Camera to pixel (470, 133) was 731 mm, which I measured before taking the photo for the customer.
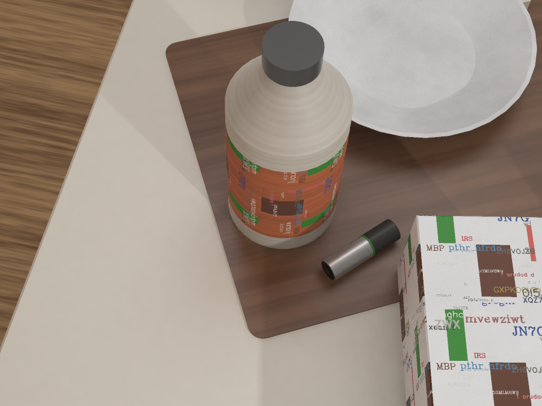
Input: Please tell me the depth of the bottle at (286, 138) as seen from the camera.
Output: The depth is 557 mm.
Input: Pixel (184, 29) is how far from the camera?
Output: 777 mm from the camera.
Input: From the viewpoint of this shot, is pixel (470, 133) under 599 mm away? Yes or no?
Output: no
